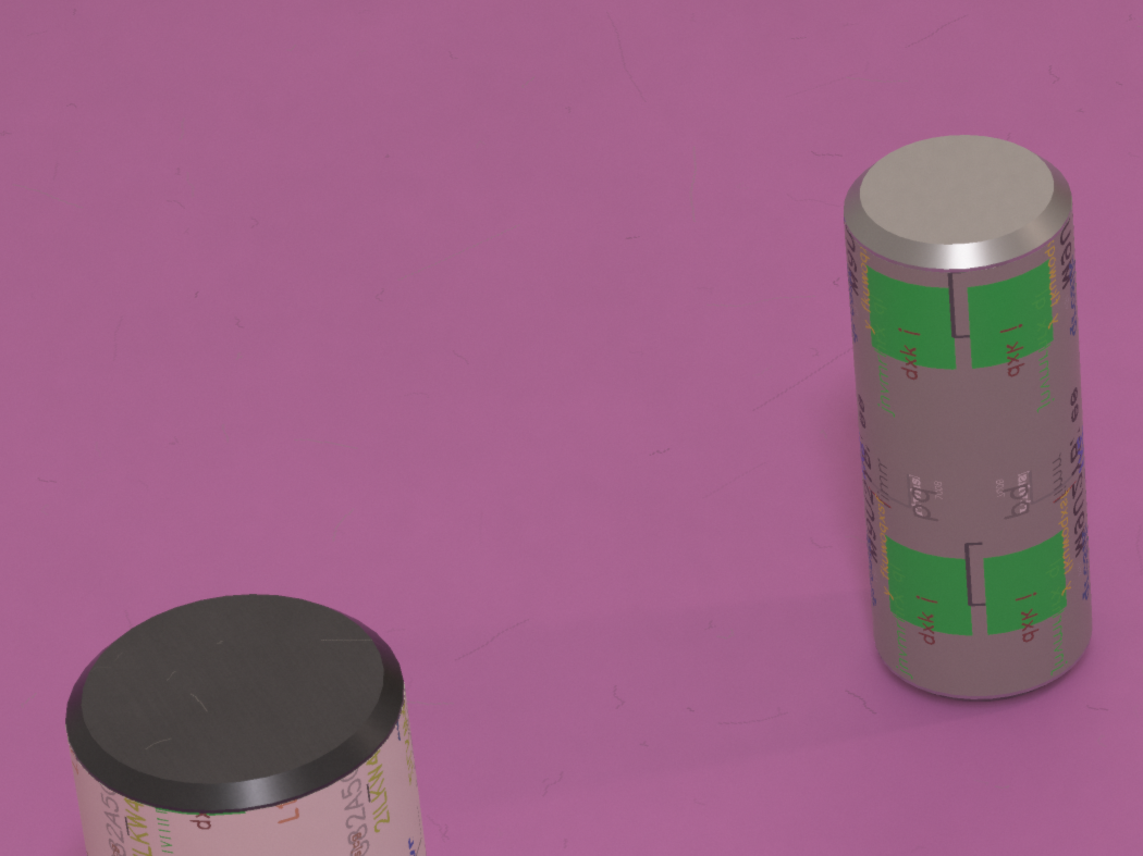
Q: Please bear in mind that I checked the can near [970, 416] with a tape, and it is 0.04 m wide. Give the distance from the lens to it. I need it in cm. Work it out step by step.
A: Real span = 4.0 cm (from the question)
Endpoints: (859, 423), (1081, 413)
Span in pixels = sqrt((1081 - 859)^2 + (423 - 413)^2) = 222 px
Focal length ≈ 6560 px
Depth = focal length * real span / span in pixels = 6560 * 4.0 / 222 = 118.2 cm
